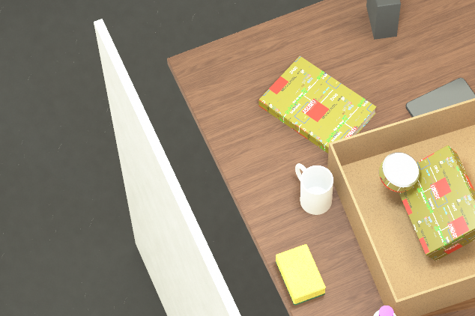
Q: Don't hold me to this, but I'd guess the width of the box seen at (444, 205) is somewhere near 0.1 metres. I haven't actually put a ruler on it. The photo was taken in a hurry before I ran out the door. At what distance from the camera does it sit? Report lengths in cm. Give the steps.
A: Physical size ≈ 15.1 cm
Endpoints: (410, 217), (473, 188)
Apparent size = sqrt((473 - 410)^2 + (217 - 188)^2) = 69 px
Focal length ≈ 1500 px
Distance from the camera = focal length * physical size / apparent size = 1500 * 15.1 / 69 = 328.3 cm
